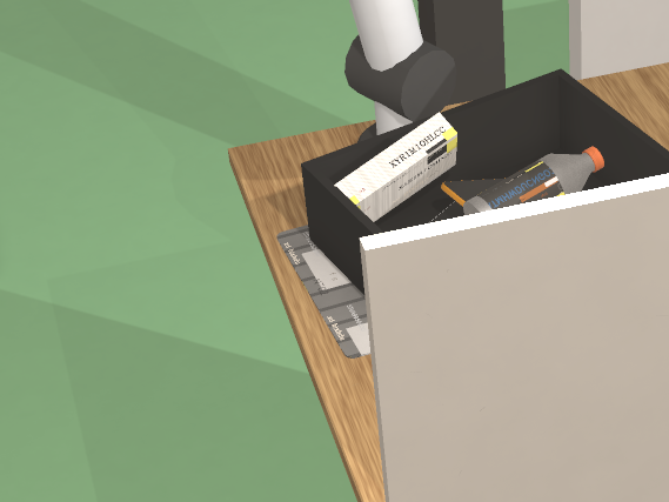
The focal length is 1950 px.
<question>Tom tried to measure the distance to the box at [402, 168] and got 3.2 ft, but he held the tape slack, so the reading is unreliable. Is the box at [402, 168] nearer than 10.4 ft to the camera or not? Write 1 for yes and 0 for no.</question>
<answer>1</answer>
